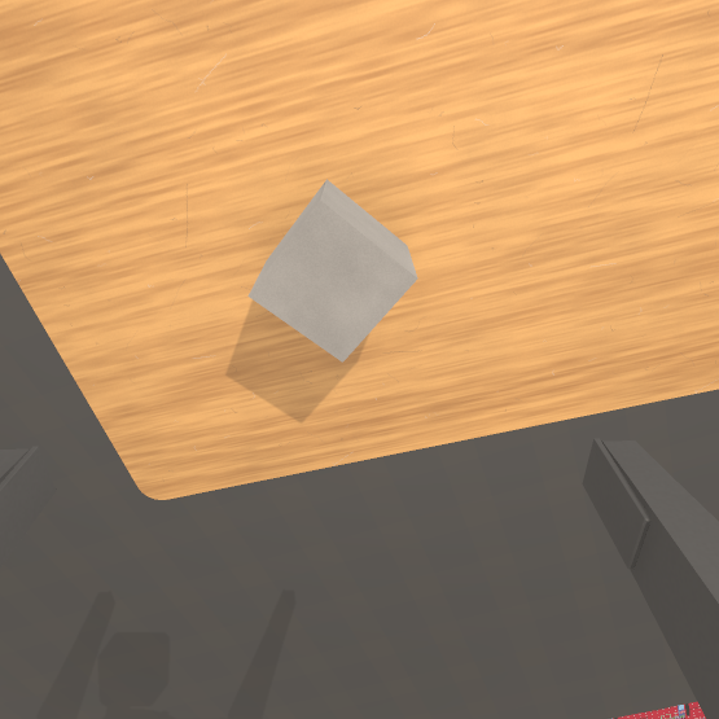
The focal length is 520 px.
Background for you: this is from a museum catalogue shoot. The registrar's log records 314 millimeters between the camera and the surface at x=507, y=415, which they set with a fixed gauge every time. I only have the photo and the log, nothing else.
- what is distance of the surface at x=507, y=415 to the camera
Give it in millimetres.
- 314 millimeters.
